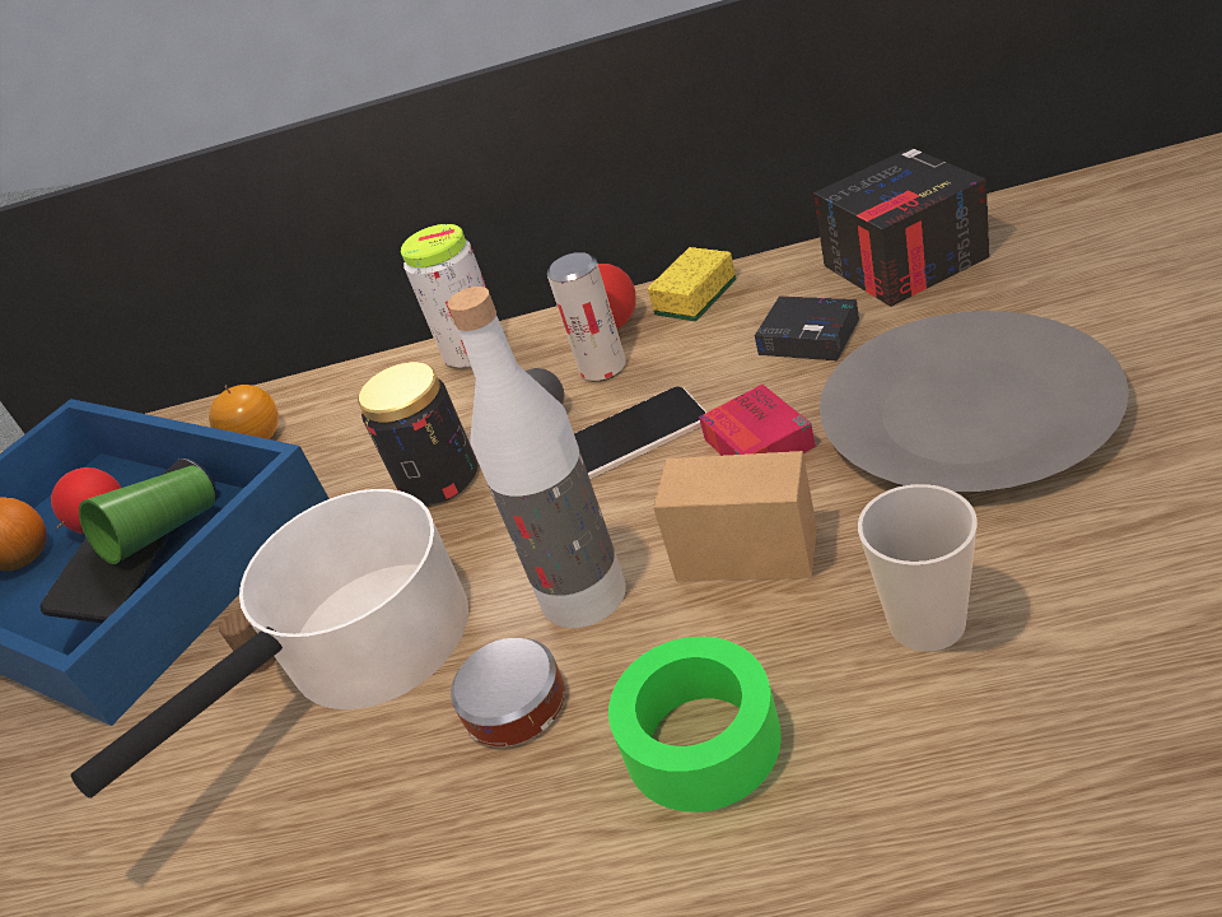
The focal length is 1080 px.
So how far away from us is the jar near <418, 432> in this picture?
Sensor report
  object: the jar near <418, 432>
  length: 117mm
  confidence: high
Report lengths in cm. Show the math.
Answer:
True size ≈ 11.7 cm (your figure)
Opposite edges: (387, 370), (450, 497)
Size in pixels = sqrt((450 - 387)^2 + (497 - 370)^2) = 142 px
Depth = focal length * true size / size in pixels = 1080 * 11.7 / 142 = 89.0 cm
